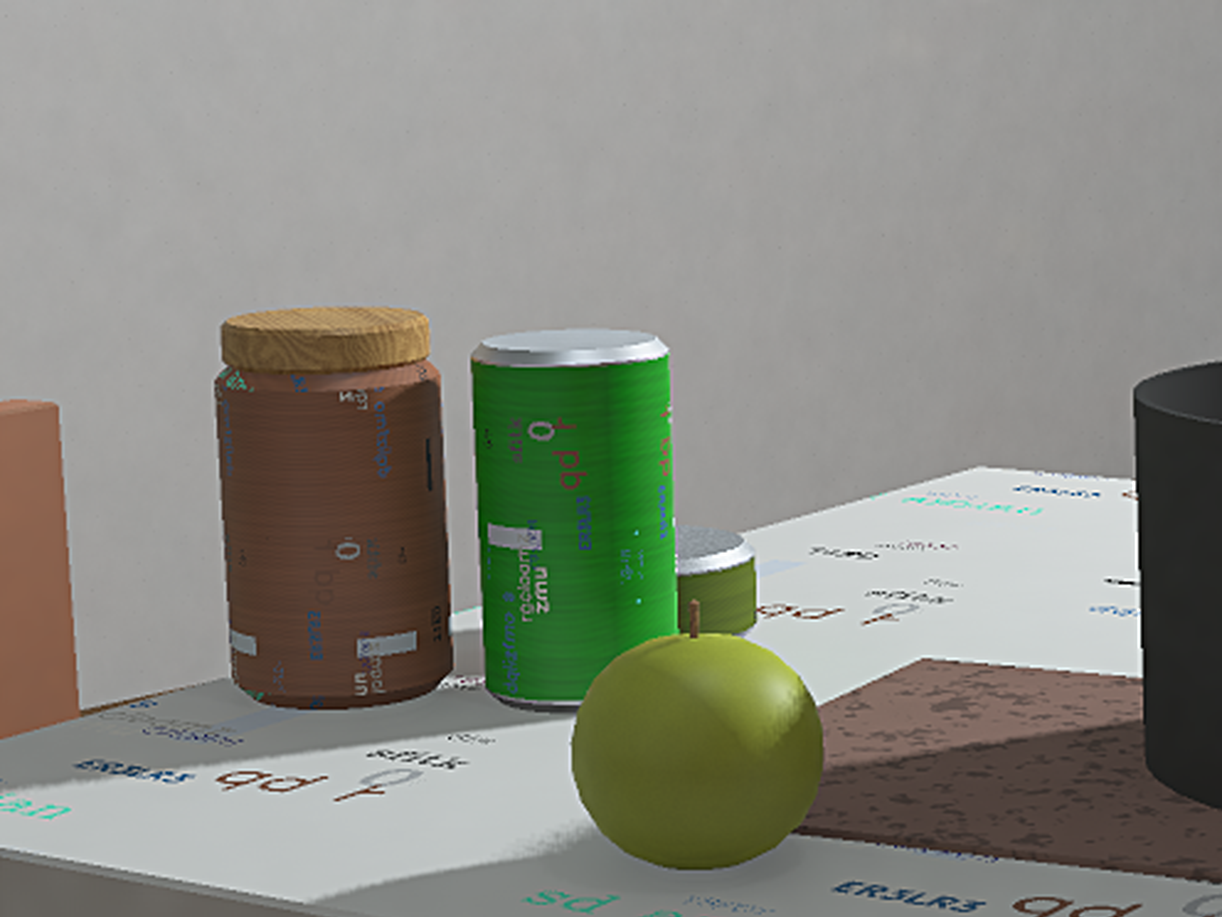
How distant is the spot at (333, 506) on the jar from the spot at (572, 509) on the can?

8.1 cm

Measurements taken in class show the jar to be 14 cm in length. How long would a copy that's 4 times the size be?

56 cm

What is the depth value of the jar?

116.9 cm

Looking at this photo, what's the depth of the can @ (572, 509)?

116.1 cm

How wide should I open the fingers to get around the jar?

7.6 cm

